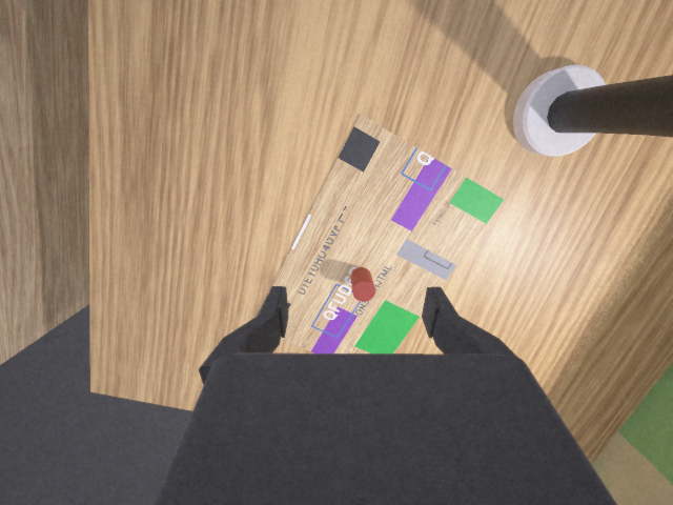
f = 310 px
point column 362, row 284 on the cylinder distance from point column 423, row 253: 9.7 centimeters.
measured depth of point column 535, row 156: 36.8 centimeters.
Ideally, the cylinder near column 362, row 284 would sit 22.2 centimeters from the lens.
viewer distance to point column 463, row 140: 36.1 centimeters.
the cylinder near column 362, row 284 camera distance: 37.4 centimeters.
